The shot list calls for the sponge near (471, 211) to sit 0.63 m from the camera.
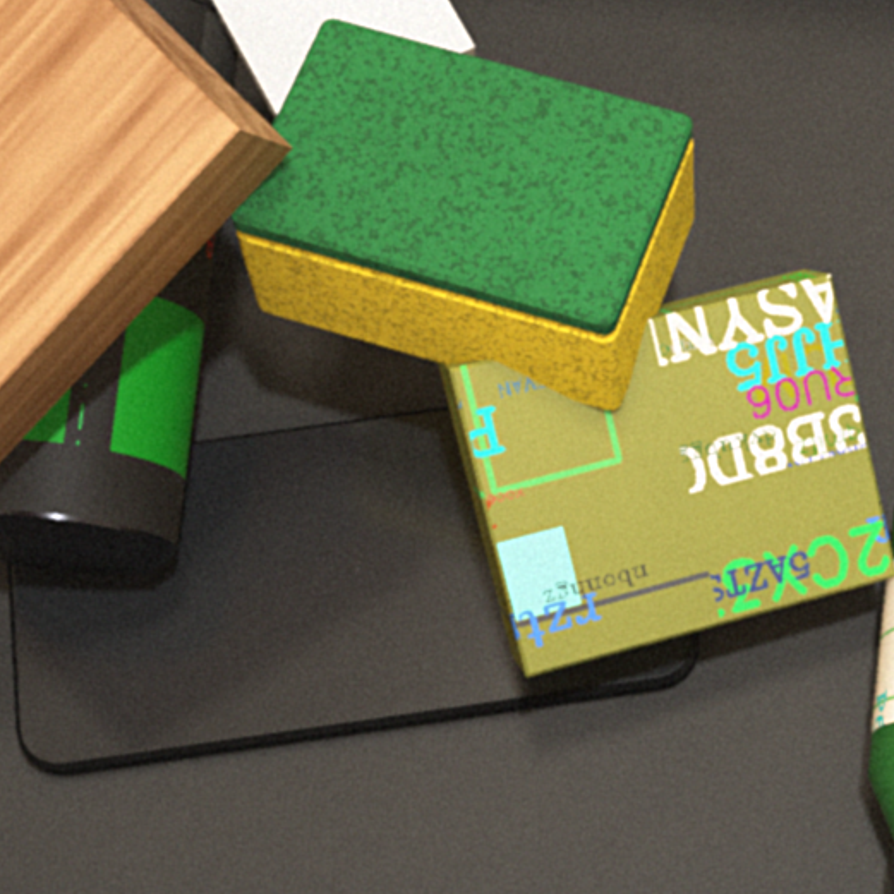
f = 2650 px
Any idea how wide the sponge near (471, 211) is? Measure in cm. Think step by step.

Depth ≈ 57.3 cm
Opposite edges: (284, 158), (673, 270)
Apparent size = √((673 - 284)² + (270 - 158)²) = 405 px
Physical size = depth × apparent size / focal length = 57.3 × 405 / 2650 = 8.8 cm
